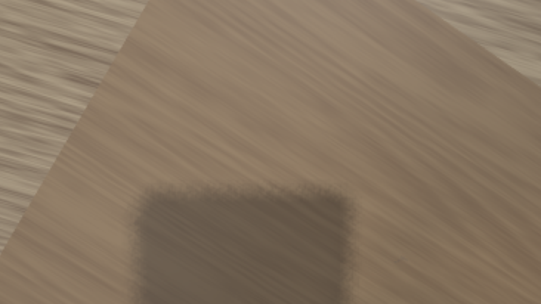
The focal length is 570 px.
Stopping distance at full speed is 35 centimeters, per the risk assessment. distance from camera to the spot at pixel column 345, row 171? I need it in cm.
17.8 centimeters
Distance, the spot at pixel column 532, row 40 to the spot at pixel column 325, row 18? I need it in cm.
6.2 centimeters
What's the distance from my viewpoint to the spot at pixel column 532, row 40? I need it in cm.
16.8 centimeters
